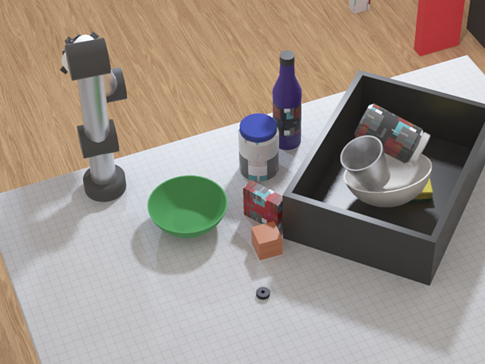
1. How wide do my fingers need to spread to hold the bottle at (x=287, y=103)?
Around 0.06m across.
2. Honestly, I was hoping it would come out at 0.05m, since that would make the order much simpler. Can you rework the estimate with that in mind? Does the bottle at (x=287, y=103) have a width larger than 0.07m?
no
